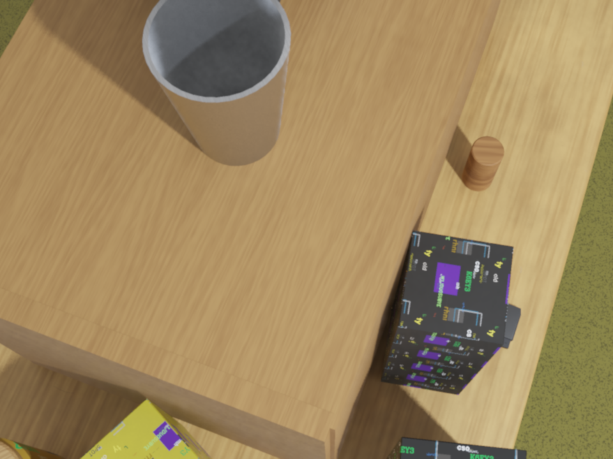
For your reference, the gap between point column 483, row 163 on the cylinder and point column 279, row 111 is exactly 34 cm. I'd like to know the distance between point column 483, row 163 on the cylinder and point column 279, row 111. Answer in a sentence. Going straight from point column 483, row 163 on the cylinder to point column 279, row 111 covers 34 cm.
